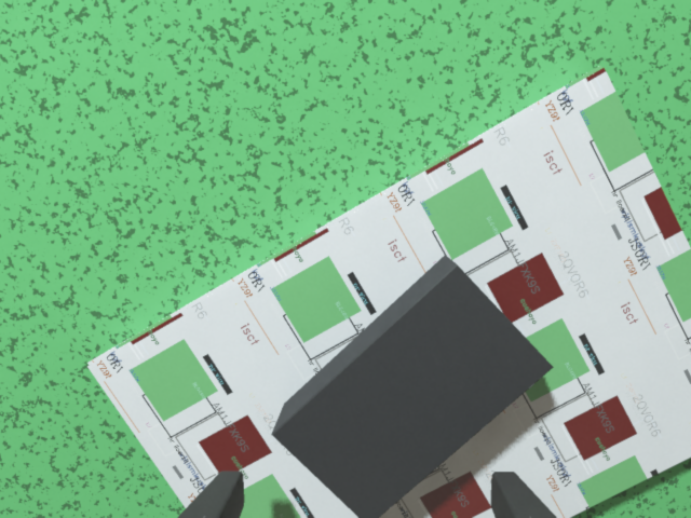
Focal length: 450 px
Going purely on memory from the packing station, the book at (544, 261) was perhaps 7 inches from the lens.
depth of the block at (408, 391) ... 5 inches.
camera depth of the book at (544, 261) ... 6 inches.
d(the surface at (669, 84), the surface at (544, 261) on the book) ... 3 inches.
